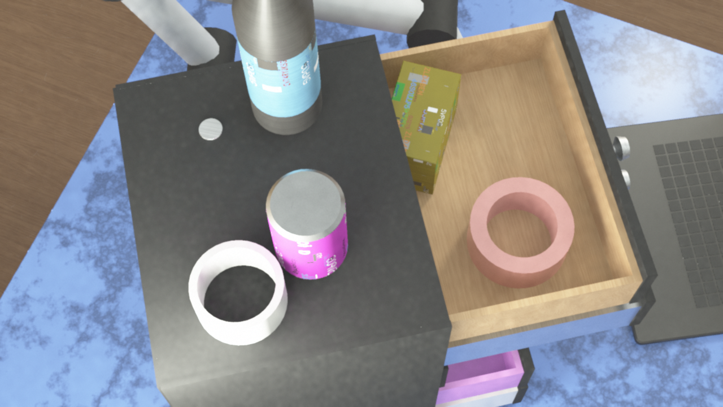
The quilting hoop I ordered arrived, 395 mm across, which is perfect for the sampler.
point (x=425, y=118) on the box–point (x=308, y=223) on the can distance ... 242 mm
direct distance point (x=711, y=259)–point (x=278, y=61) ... 853 mm
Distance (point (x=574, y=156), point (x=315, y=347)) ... 390 mm
